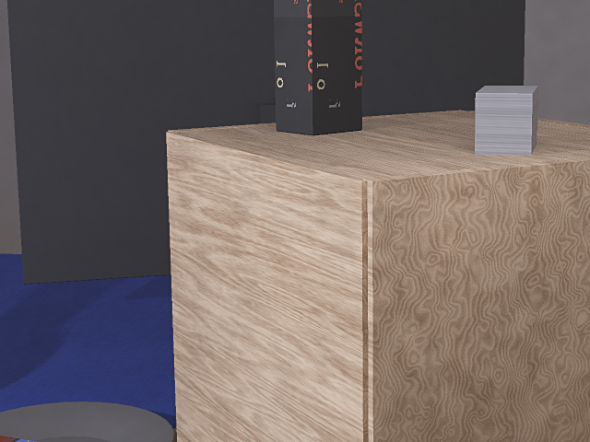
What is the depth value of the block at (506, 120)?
0.73 metres
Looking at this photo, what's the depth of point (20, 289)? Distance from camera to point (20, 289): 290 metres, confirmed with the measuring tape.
That 290 metres doesn't fit this picture. I'd estimate 1.678 metres.
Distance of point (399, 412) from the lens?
0.668 metres
